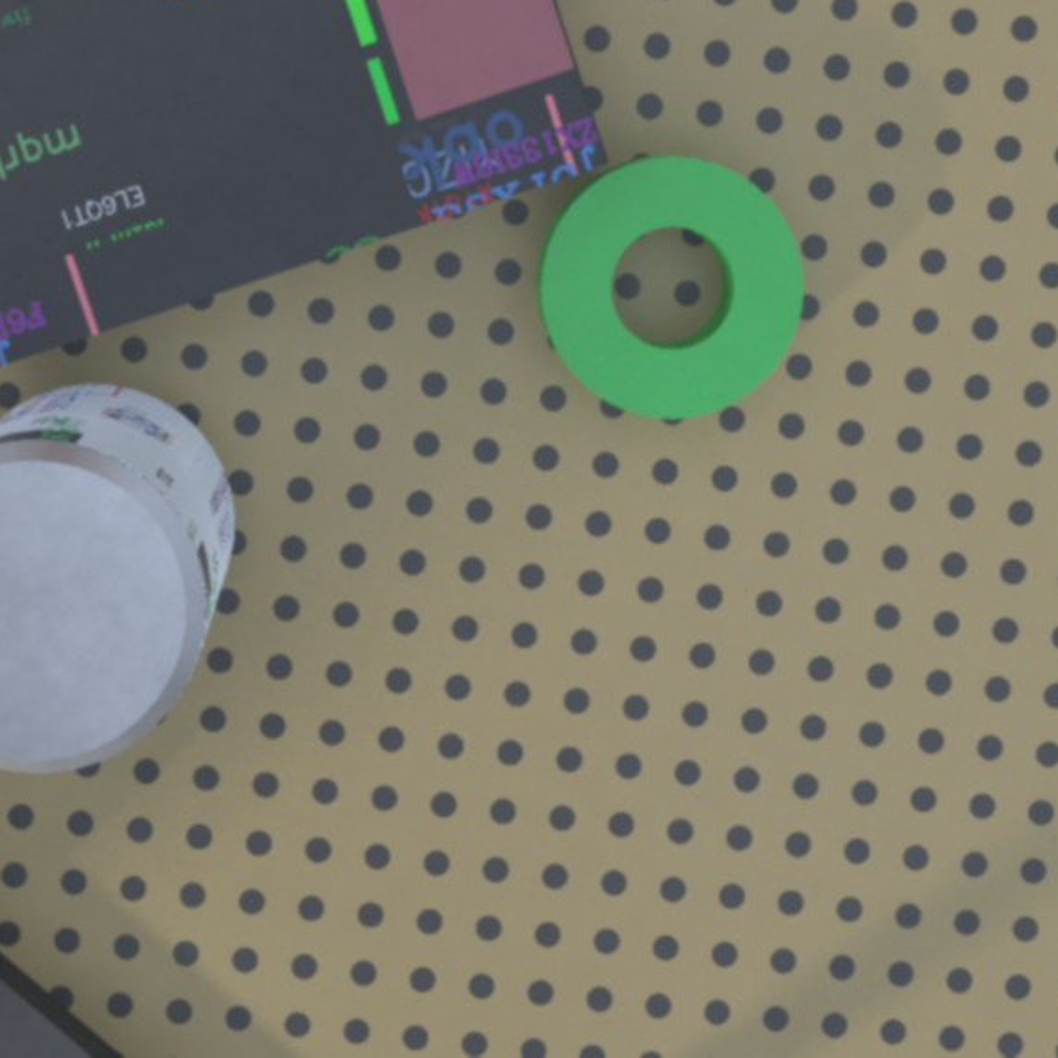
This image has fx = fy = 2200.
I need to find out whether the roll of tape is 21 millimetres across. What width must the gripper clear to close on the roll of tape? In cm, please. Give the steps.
Depth ≈ 56.9 cm
Endpoints: (537, 287), (801, 287)
Size in pixels = 801 − 537 = 264 px
Physical size = depth × size in pixels ÷ focal length = 56.9 × 264 ÷ 2200 = 6.8 cm
